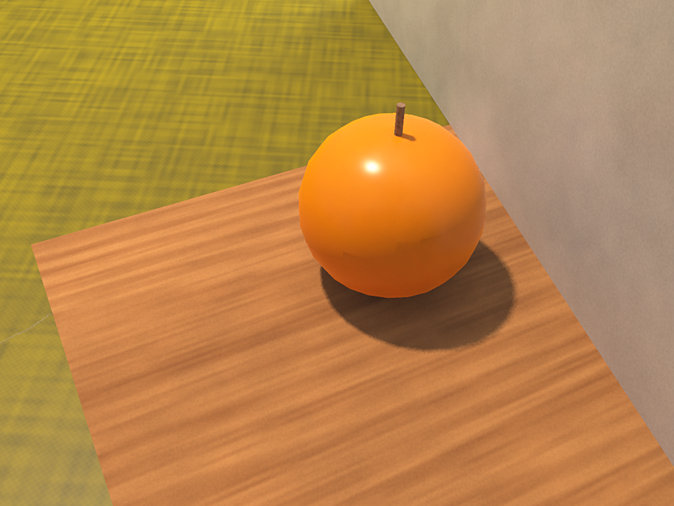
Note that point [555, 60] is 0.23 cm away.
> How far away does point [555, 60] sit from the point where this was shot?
Roughly 0.23 m. The 0.23 cm figure must have the wrong number or unit.
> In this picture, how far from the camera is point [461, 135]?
About 0.32 m
